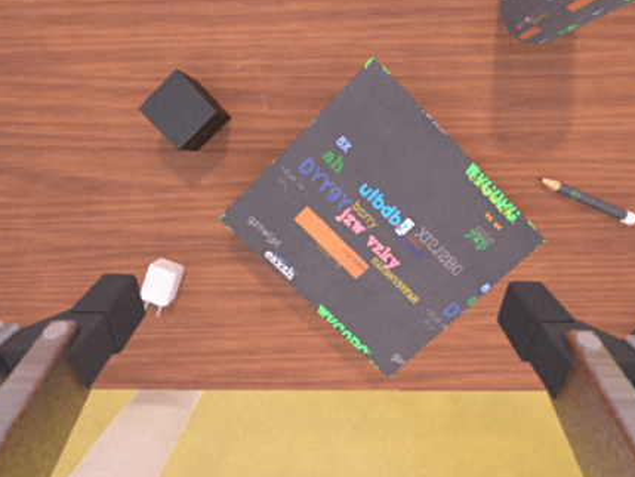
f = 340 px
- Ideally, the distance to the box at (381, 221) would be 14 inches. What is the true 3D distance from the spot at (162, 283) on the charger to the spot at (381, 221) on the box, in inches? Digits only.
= 8
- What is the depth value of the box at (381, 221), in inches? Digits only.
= 10.4
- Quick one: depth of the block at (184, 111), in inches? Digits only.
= 9.9
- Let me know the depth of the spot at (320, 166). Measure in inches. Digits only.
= 10.1
